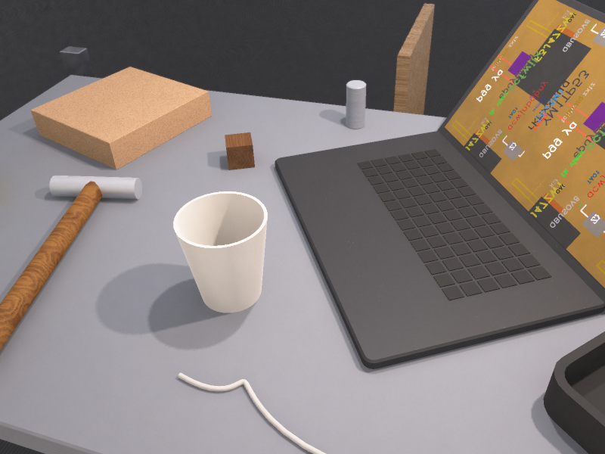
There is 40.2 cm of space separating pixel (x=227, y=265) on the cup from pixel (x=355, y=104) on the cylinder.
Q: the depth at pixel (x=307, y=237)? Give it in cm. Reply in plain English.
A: The depth at pixel (x=307, y=237) is 64.9 cm.
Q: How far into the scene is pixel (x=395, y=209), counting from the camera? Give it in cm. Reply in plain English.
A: In camera coordinates, pixel (x=395, y=209) has a depth of 67.4 cm.
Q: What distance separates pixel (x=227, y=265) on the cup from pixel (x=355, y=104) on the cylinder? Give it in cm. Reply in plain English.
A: Straight-line distance, pixel (x=227, y=265) on the cup to pixel (x=355, y=104) on the cylinder: 40.2 cm.
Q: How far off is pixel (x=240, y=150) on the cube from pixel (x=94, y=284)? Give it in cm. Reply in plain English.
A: Measured in 3D, the distance from pixel (x=240, y=150) on the cube to pixel (x=94, y=284) is 26.1 cm.
